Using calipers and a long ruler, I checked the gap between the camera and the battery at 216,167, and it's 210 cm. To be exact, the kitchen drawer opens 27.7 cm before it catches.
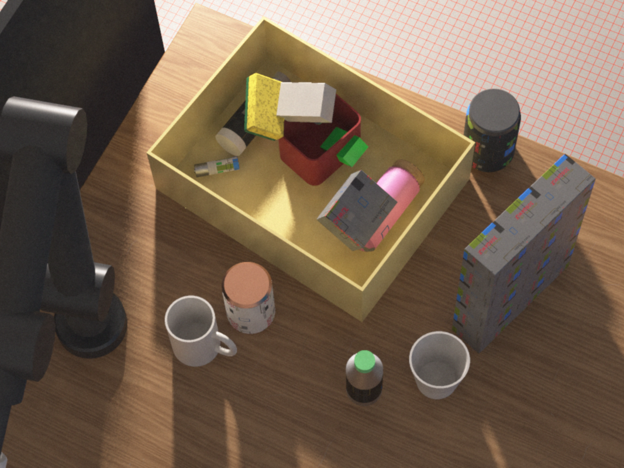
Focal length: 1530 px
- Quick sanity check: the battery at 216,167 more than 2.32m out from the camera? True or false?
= false
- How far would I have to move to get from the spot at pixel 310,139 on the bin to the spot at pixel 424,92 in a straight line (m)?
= 0.79
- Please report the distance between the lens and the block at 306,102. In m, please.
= 2.02
